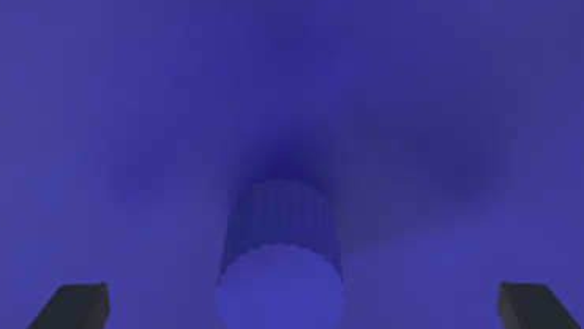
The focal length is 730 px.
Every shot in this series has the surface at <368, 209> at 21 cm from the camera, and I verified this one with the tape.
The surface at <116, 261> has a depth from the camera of 21.7 cm.
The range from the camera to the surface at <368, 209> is 21 cm.
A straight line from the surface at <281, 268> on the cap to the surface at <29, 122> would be 8.1 cm long.
